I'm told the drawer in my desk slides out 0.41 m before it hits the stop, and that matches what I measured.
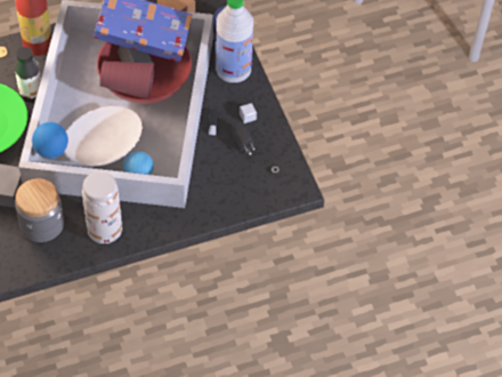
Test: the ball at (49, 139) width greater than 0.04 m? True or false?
true
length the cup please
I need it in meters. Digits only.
0.1
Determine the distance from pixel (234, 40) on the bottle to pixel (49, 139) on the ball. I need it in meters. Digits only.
0.4
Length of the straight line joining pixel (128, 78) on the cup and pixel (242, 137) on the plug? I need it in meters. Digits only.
0.24
